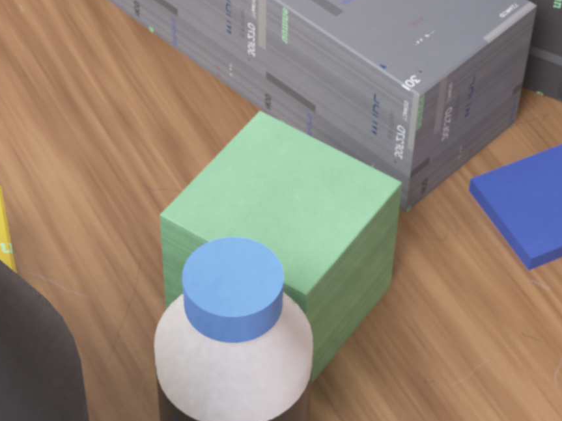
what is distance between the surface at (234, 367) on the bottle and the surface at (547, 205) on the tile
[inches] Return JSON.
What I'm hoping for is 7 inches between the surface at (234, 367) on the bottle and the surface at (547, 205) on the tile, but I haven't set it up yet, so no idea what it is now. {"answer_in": 8}
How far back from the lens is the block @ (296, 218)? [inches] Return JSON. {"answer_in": 22}
